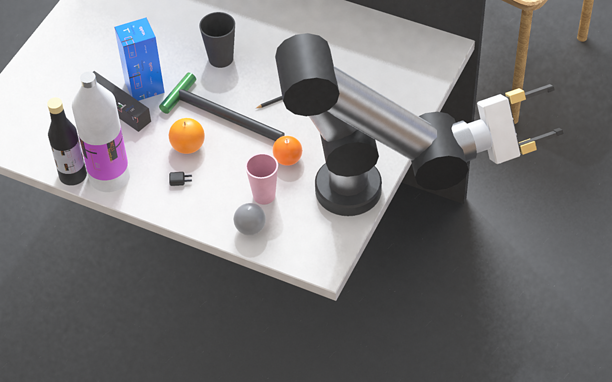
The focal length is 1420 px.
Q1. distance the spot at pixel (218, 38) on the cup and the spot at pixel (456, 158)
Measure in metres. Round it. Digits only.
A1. 0.7

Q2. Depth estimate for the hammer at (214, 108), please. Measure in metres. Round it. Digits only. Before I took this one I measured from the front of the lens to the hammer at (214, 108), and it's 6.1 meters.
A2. 6.1

